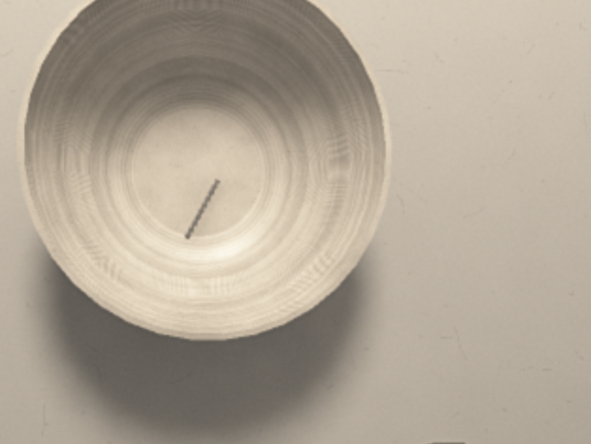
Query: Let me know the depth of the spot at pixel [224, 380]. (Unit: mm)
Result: 332 mm
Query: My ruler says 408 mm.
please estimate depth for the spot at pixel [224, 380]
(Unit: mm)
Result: 408 mm
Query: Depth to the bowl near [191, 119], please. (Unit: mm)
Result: 412 mm
